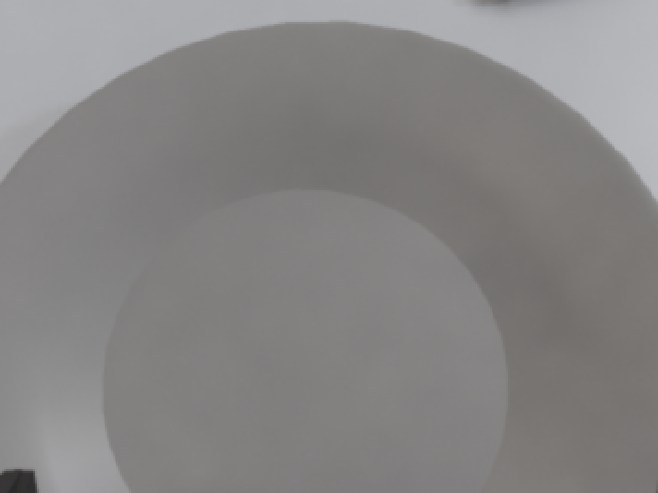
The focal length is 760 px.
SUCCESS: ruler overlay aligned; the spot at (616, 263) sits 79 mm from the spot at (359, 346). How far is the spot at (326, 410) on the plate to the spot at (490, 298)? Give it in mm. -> I get 63 mm.
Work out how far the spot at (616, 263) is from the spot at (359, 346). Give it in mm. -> No need to estimate: it's 79 mm.
